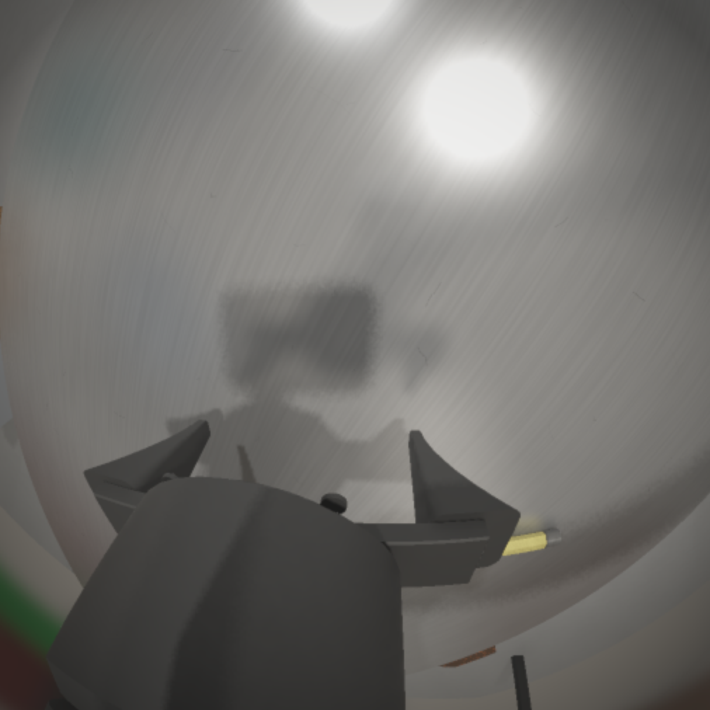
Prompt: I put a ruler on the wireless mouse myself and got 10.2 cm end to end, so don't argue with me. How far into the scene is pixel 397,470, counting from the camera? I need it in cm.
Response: 14 centimetres

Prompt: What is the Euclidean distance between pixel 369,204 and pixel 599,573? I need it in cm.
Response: 30.7 centimetres

